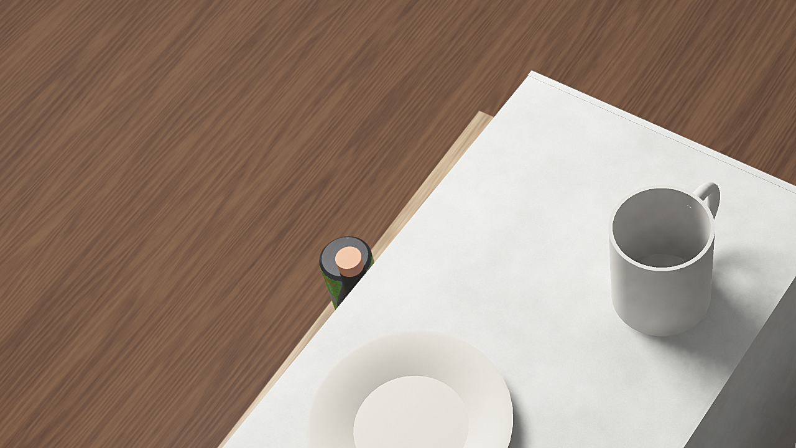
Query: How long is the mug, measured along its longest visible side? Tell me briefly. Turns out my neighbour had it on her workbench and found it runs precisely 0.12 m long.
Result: 0.12 m, as you mentioned.
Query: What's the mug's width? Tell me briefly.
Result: 0.076 m
